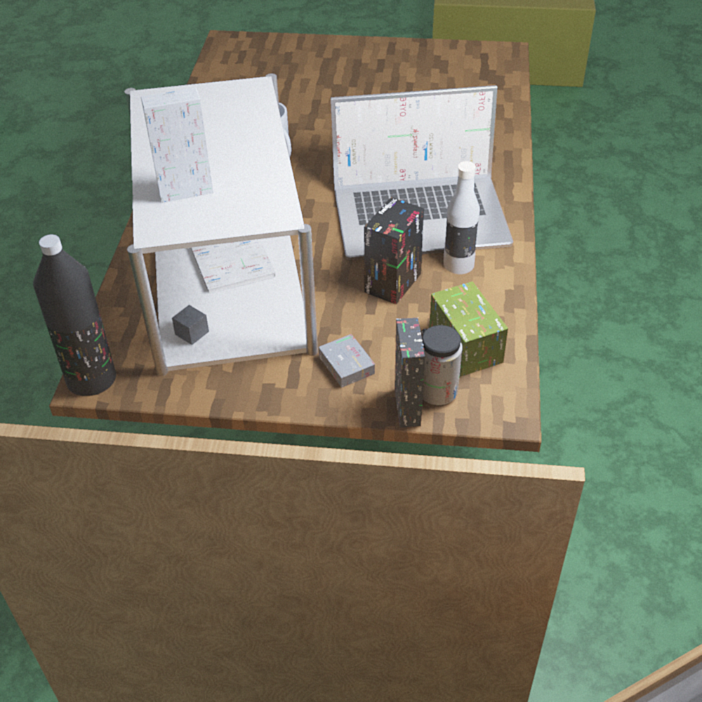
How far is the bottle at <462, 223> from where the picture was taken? approx. 6 feet
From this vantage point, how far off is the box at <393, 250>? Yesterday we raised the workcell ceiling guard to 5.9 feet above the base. approx. 5.8 feet
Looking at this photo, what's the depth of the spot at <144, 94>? approx. 6.1 feet
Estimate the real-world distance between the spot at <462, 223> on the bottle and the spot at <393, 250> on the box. approx. 0.5 feet
